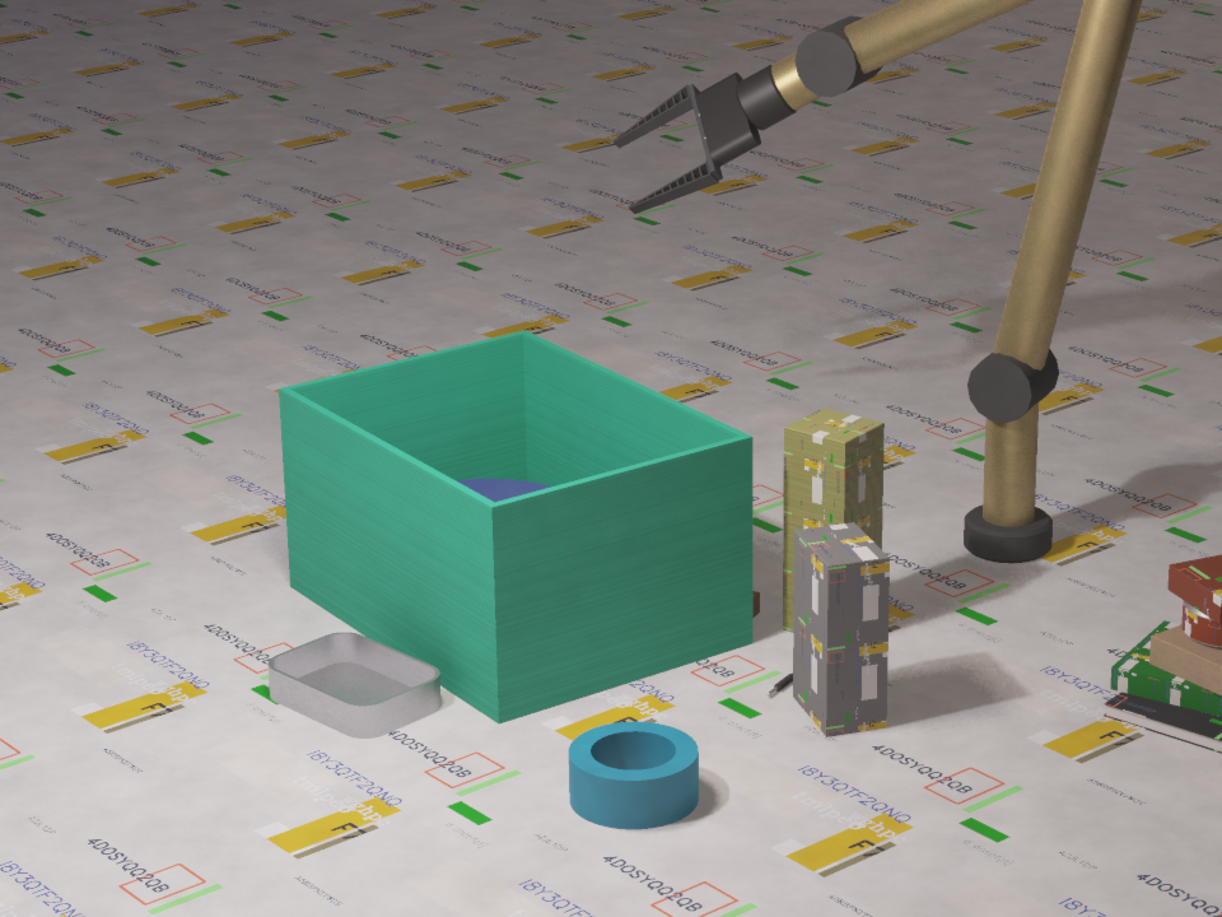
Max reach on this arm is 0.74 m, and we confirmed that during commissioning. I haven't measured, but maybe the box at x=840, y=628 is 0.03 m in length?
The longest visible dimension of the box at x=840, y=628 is 0.19 m.
